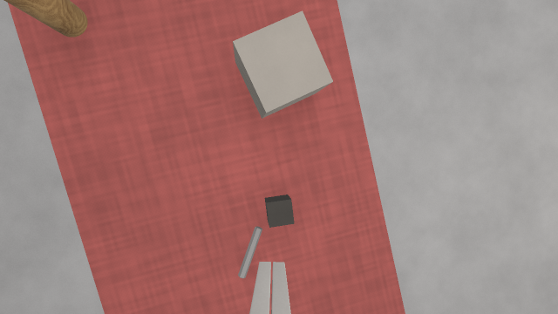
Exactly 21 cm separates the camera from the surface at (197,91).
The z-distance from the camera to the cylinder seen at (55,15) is 17 cm.
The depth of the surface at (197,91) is 21 cm.
